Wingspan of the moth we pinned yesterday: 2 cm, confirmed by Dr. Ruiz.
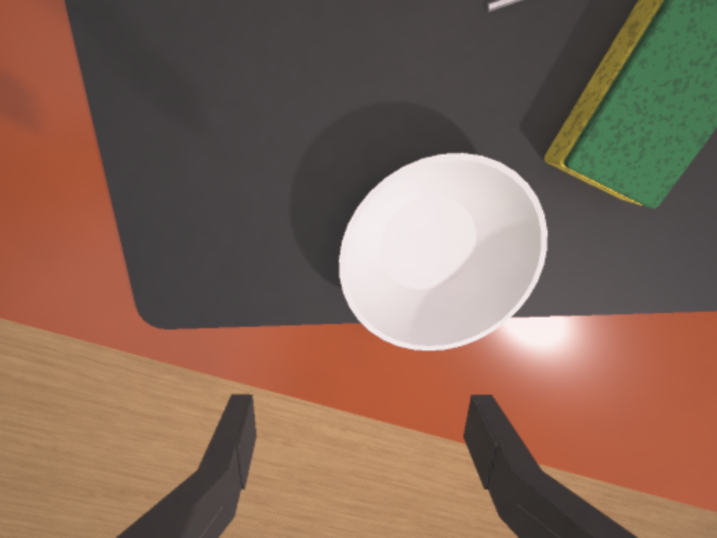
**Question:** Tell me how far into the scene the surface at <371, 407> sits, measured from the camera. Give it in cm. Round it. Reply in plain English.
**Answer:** Roughly 29 cm.

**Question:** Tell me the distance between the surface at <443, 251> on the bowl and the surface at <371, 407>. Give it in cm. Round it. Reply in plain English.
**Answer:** 13 cm or so.

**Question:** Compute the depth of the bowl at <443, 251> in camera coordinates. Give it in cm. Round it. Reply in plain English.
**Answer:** Depth: 24 cm.

